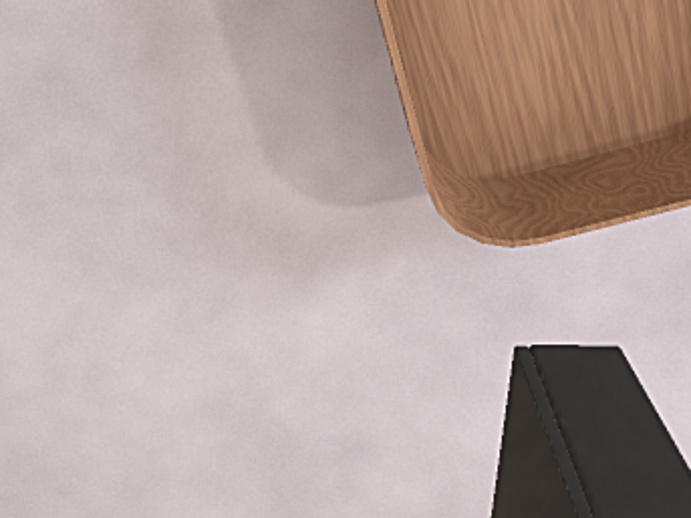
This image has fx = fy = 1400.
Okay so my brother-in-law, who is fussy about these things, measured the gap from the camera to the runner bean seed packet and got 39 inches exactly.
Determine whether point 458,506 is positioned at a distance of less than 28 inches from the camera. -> Yes
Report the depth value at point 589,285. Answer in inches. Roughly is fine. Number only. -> 18
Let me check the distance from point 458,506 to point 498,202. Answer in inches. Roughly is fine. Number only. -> 5
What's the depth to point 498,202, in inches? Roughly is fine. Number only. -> 17
